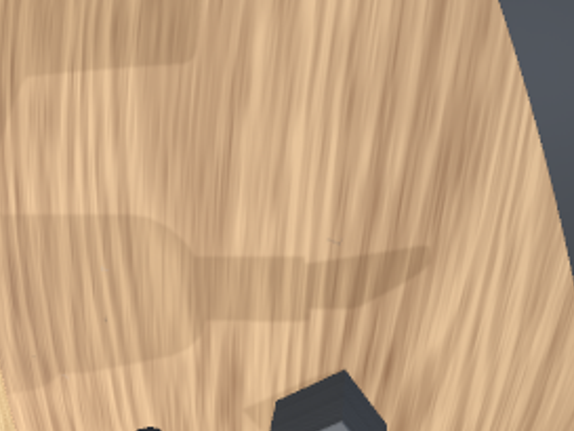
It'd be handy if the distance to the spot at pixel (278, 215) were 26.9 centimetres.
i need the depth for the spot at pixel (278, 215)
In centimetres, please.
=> 19.6 cm
